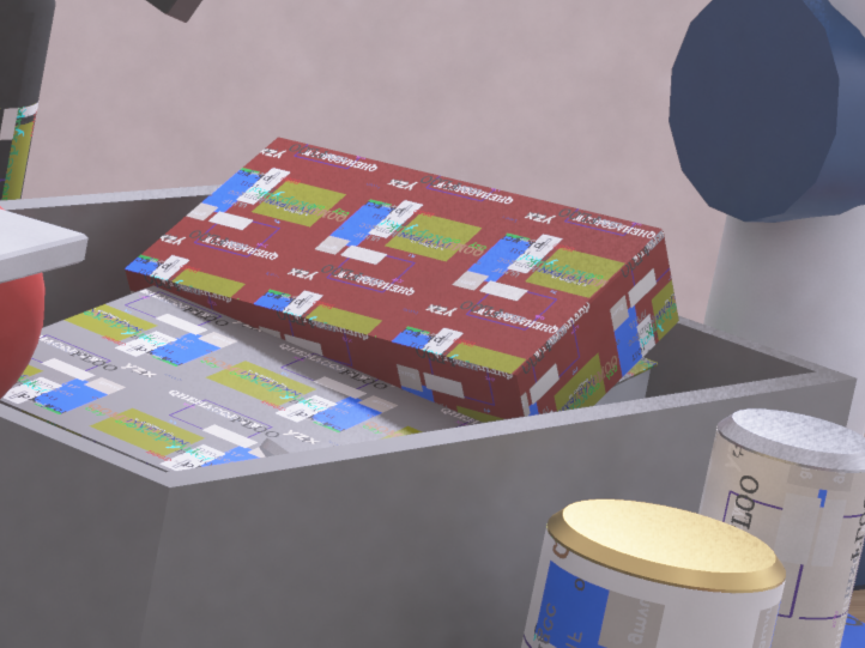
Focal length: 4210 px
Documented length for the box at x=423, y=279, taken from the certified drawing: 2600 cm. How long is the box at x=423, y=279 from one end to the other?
2600 cm can't be right. It looks like about 18 cm.
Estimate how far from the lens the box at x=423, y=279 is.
Estimated at 146 cm.
